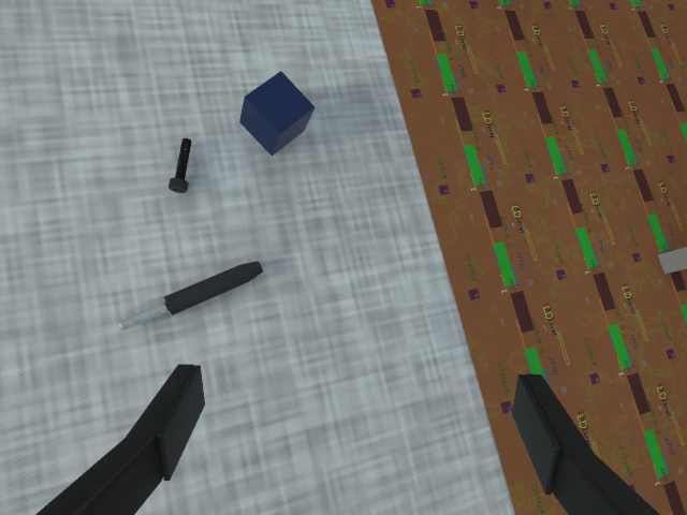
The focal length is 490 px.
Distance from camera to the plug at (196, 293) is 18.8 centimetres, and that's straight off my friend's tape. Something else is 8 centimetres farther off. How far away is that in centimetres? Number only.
26.8
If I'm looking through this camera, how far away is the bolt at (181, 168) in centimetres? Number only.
20.1
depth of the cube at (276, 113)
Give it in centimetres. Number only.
20.2
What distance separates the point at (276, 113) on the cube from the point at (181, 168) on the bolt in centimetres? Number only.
4.5
